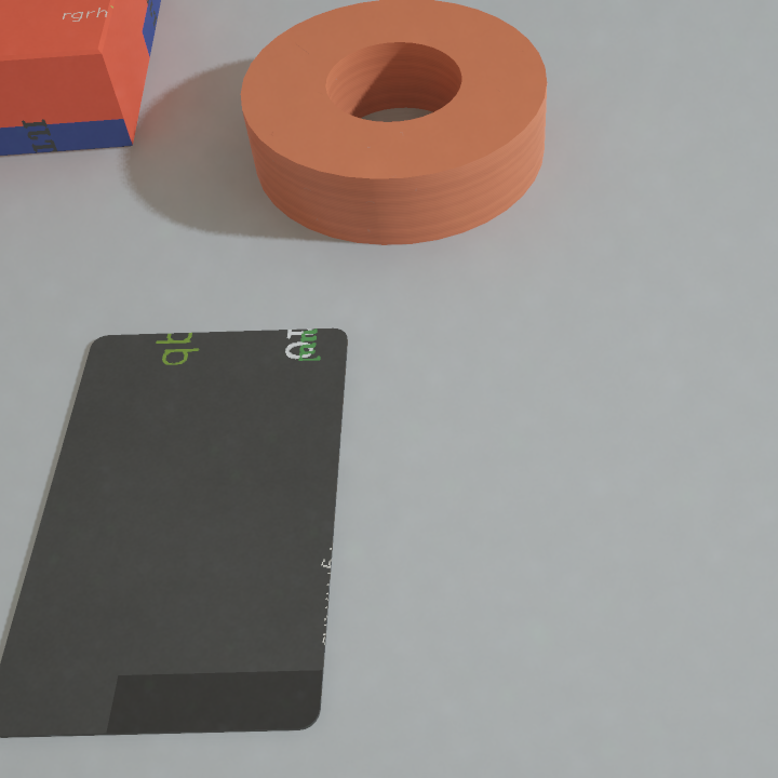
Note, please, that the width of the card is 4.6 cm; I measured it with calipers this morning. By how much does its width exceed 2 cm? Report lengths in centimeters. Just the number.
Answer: 2.6
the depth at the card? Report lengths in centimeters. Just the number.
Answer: 15.8
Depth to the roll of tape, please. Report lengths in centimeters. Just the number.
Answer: 19.1
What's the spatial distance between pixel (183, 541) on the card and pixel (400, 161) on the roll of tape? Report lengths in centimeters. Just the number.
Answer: 7.9
